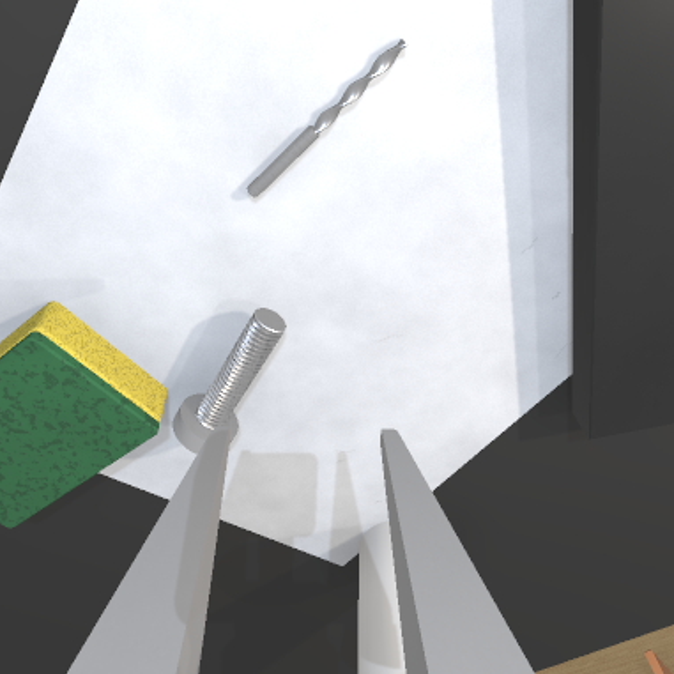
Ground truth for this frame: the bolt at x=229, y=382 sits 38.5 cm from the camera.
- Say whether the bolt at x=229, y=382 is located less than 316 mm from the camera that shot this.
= No.
